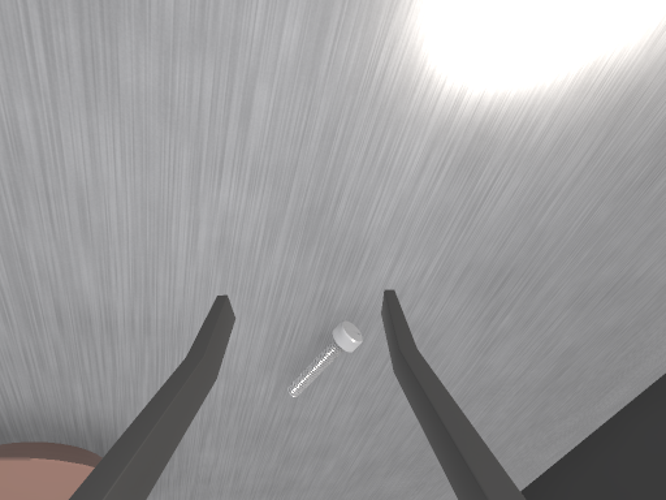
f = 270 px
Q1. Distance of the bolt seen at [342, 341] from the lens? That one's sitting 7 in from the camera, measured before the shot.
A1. 7 in

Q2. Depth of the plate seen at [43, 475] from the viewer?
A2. 8 in

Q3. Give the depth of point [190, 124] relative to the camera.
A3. 4.6 in

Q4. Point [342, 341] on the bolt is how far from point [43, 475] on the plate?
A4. 9.7 in

